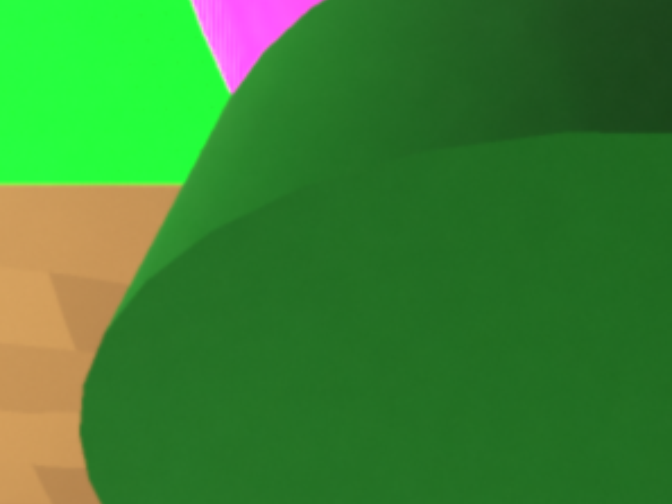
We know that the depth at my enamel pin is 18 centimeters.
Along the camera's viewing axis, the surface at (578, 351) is 1.7 centimeters out.
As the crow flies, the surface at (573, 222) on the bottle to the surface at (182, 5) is 22 centimeters.
